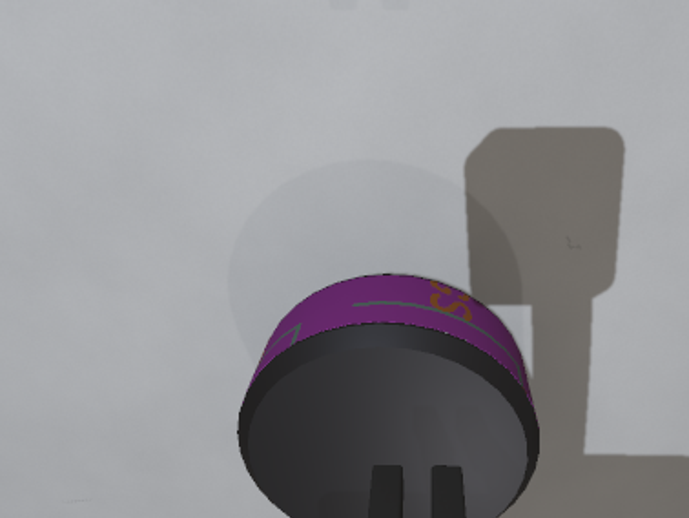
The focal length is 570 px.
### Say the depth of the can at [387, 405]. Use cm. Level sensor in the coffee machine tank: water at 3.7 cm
14.3 cm.

